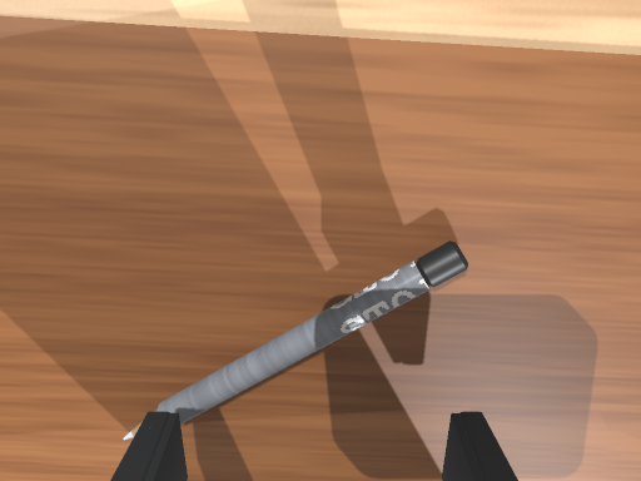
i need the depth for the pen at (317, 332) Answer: 115 mm.
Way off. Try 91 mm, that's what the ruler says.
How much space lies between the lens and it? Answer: 91 mm.
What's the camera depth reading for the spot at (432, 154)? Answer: 83 mm.
